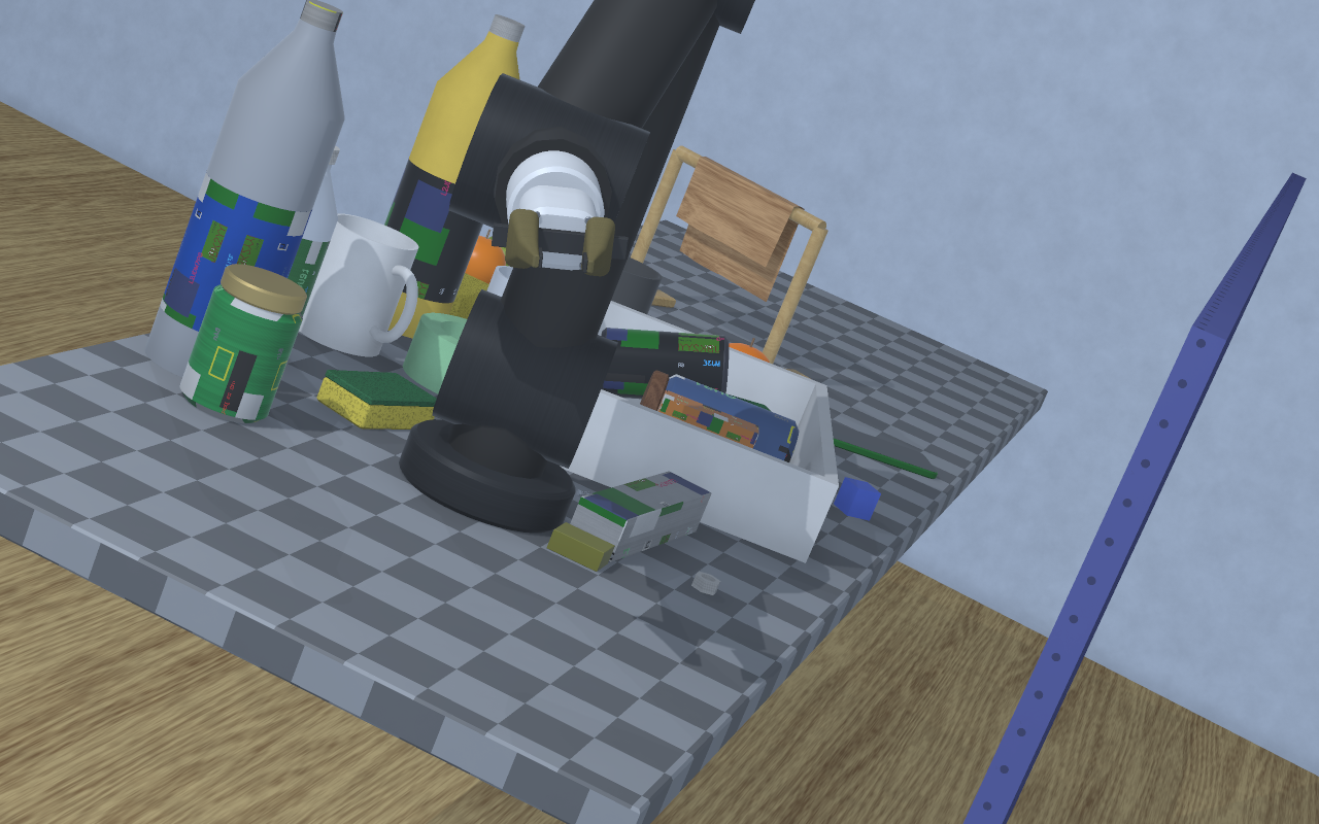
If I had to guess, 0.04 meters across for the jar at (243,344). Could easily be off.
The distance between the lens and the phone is 2.56 meters.
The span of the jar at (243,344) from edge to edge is 0.07 meters.
